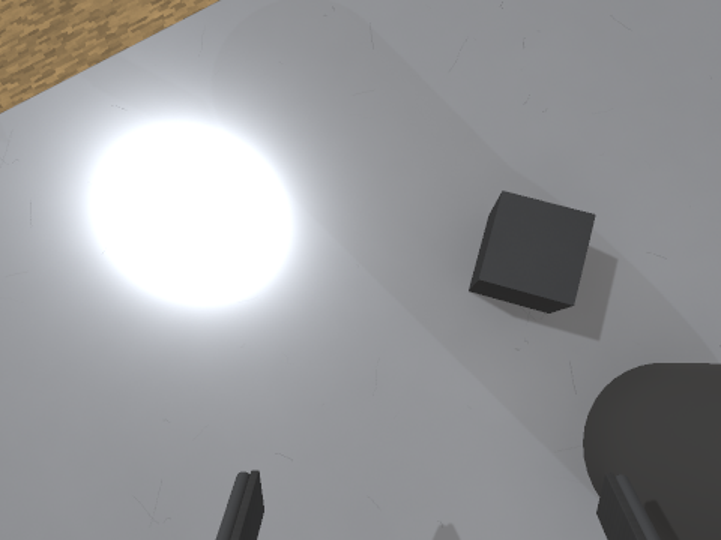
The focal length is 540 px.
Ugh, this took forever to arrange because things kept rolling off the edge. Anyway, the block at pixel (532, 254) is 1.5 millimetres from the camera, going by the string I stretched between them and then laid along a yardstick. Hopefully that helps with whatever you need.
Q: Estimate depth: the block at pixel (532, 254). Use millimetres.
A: About 195 millimetres, going by the photo. Is 1.5 millimetres a typo?
